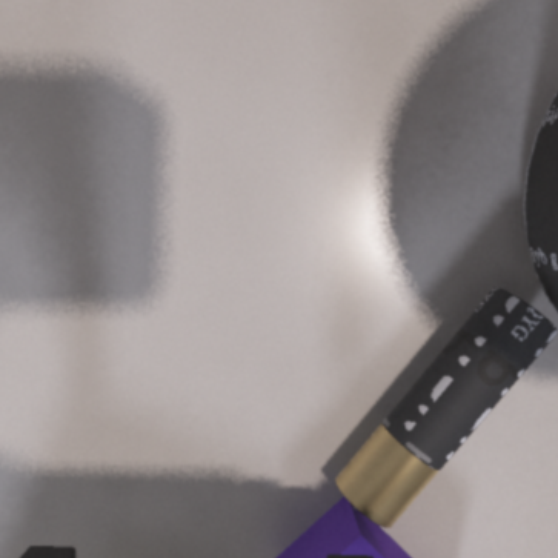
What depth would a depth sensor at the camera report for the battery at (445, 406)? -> 110 mm from the camera.
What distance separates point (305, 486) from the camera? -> 125 mm.
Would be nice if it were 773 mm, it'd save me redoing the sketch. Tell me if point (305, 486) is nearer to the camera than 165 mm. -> yep
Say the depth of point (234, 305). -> About 120 mm.
